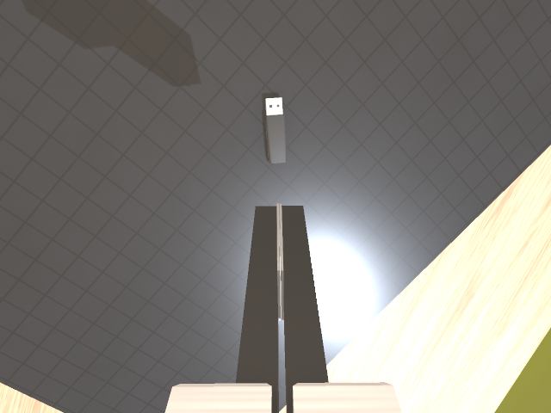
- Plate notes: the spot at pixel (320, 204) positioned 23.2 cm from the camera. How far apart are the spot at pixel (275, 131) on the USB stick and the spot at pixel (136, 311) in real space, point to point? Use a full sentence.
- The spot at pixel (275, 131) on the USB stick and the spot at pixel (136, 311) are 18.1 cm apart.
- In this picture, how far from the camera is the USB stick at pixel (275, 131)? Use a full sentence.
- The camera depth at the USB stick at pixel (275, 131) is 20.6 cm.
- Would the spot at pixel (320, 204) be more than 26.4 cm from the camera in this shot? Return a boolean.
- False
